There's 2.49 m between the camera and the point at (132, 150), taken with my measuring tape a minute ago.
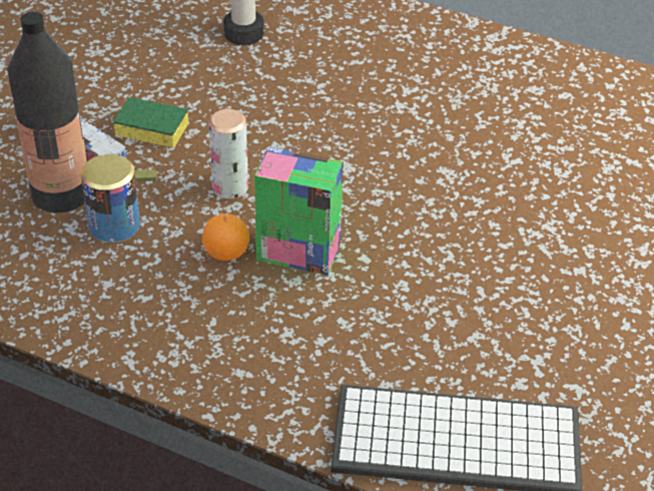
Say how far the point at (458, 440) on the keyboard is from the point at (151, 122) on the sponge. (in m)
Straight line: 0.92 m.
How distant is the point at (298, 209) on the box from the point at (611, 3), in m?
2.99 m
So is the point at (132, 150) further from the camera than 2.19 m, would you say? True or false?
True
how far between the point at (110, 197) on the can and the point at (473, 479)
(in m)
0.79 m
